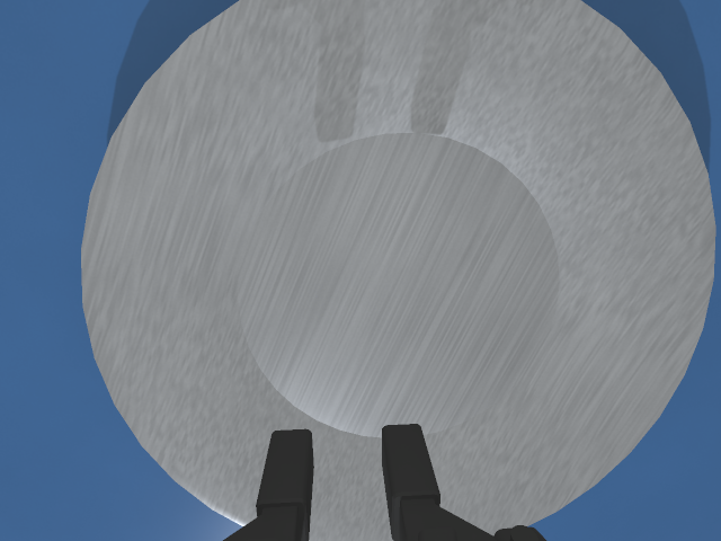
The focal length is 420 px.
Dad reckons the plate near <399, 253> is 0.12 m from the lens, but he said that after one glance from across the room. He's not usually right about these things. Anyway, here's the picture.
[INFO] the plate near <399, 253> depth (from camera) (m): 0.14
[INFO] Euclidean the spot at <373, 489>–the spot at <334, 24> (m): 0.16
